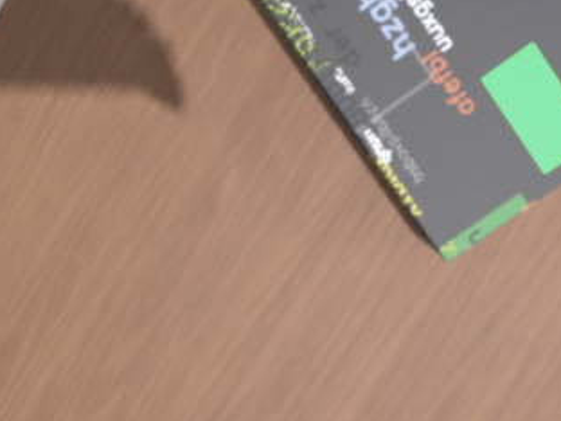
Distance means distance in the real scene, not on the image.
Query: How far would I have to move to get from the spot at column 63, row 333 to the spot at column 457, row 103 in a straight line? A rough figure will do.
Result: 22 centimetres
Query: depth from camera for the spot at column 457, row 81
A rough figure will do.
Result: 31 centimetres
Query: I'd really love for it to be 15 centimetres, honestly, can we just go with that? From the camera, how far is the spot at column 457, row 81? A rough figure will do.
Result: 31 centimetres
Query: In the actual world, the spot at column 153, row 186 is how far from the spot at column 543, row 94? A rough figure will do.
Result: 18 centimetres
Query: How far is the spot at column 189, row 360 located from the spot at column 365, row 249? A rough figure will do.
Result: 10 centimetres
